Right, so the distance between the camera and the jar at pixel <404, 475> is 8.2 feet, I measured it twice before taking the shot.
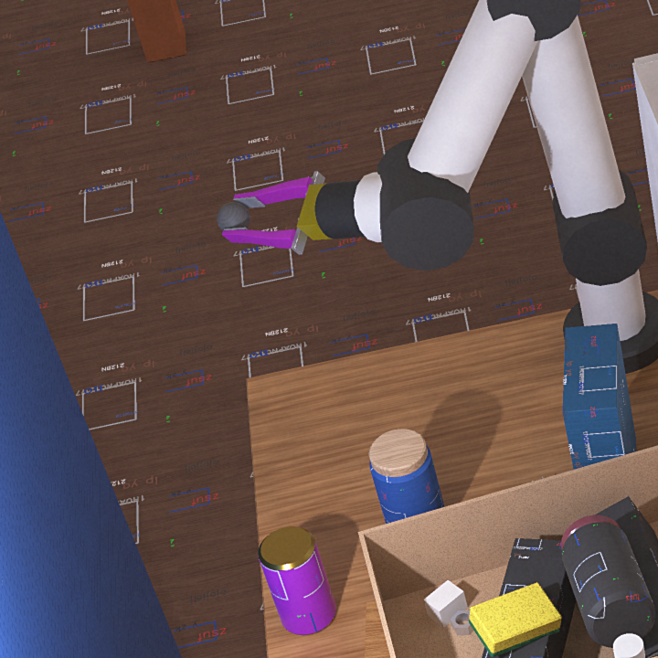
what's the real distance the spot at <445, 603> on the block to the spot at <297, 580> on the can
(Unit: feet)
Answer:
approx. 0.6 feet
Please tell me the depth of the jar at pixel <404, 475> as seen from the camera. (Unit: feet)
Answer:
8.2 feet
